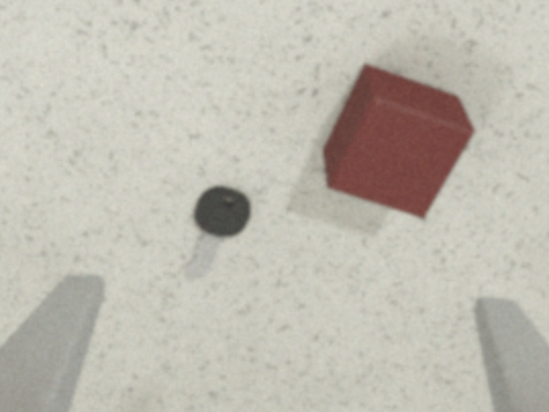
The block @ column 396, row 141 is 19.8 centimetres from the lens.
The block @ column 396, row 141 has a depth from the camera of 19.8 centimetres.
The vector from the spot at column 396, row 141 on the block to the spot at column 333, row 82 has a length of 2.6 centimetres.
